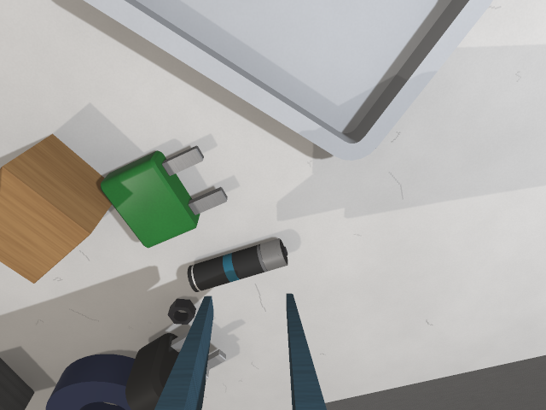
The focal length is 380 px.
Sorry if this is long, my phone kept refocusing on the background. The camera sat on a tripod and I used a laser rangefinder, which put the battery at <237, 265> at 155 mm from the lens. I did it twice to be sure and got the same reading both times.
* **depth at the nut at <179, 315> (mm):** 179
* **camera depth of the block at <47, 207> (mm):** 116
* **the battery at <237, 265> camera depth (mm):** 155
